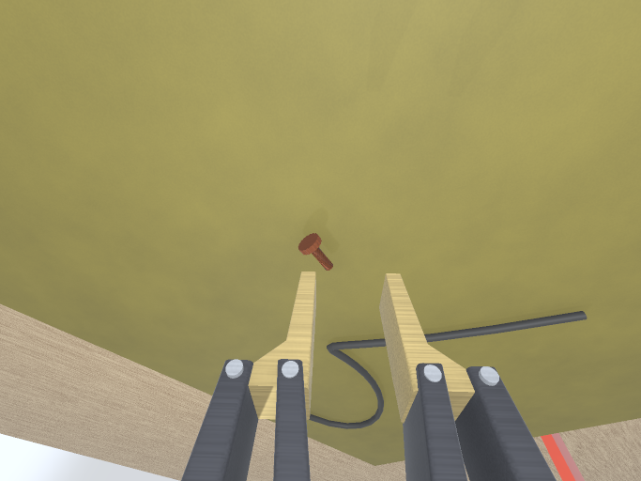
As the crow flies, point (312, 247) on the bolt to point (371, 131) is 6.8 cm.
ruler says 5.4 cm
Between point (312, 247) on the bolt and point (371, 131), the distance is 5.4 cm.
